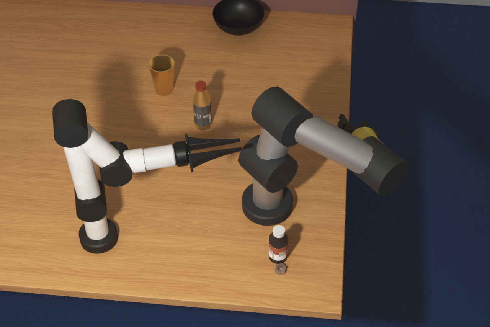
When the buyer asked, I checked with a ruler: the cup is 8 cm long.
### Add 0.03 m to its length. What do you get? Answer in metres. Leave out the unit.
0.11

